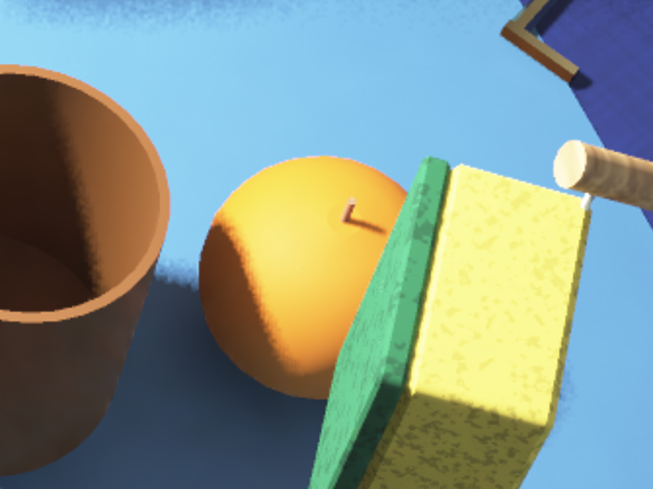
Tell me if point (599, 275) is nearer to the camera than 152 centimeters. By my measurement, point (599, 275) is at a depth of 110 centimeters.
yep

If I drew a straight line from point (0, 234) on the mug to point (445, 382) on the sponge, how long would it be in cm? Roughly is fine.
about 36 centimeters

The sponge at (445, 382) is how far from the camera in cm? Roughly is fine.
about 71 centimeters

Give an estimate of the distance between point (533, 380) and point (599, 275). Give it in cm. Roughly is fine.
about 38 centimeters

